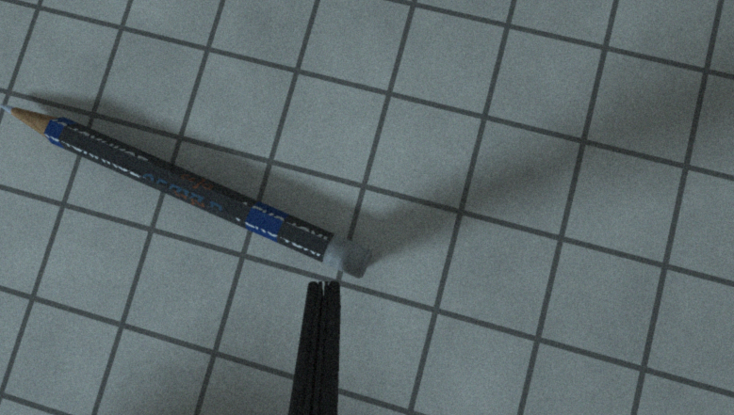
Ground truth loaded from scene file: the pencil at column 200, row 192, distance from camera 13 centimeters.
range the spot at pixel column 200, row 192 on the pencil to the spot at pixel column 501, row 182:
10.7 centimeters
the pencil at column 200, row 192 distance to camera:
13 centimeters
